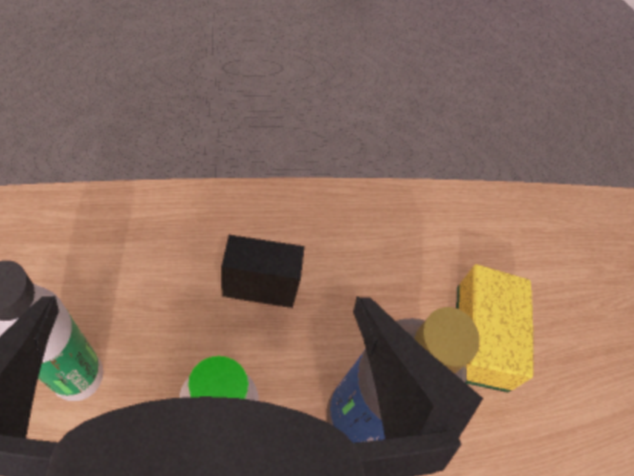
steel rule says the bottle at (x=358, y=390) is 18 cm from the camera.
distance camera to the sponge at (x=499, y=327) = 25 cm.
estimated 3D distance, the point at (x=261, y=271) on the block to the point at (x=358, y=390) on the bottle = 9 cm.
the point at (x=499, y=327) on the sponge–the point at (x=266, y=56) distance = 134 cm.
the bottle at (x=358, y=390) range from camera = 18 cm.
